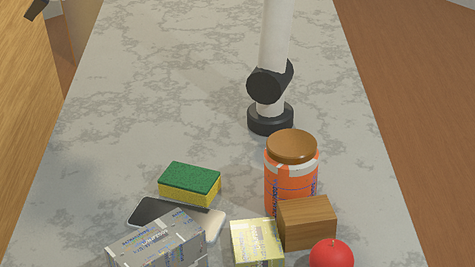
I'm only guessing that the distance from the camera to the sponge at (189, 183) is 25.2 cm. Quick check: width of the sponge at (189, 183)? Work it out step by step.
Distance ≈ 100.7 cm
Edge pixels: (184, 201), (193, 166)
Span in the image = √((193 - 184)² + (201 - 166)²) = 36 px
Focal length ≈ 600 px
Actual span = distance · span in the image / focal length = 100.7 · 36 / 600 = 6.0 cm
